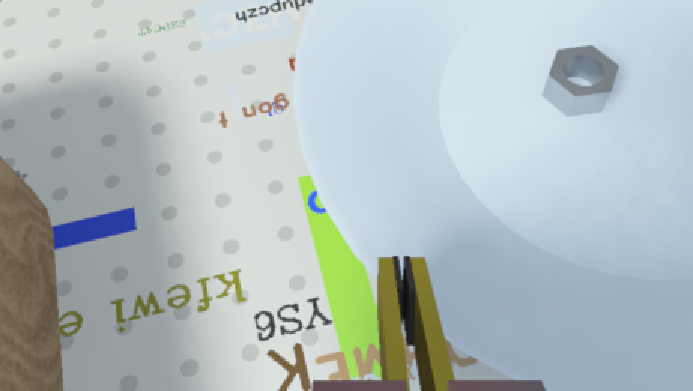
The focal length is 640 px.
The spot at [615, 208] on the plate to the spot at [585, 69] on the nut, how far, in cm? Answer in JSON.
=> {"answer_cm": 4.9}
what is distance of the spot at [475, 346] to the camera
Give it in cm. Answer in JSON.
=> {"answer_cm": 14.5}
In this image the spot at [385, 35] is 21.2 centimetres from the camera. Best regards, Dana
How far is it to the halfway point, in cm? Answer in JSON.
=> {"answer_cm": 10.6}
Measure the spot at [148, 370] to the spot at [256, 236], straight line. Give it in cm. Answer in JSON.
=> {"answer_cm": 4.8}
